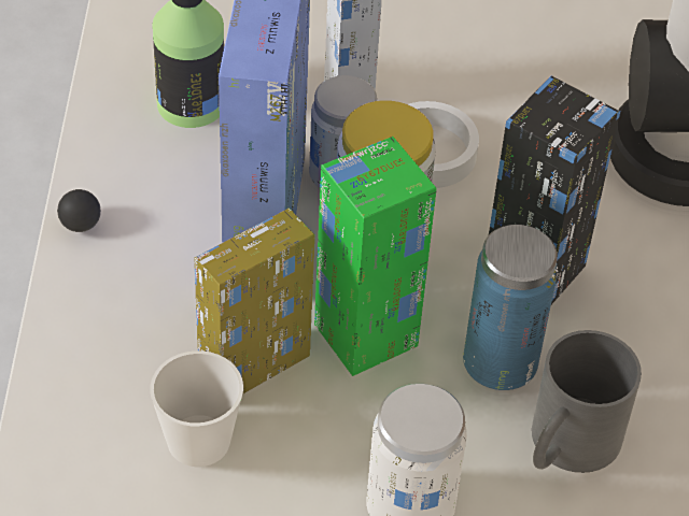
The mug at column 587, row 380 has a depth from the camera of 5ft.
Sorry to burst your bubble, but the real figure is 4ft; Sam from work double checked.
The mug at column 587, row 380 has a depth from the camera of 4ft.
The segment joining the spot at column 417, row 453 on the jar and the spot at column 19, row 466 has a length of 1ft.
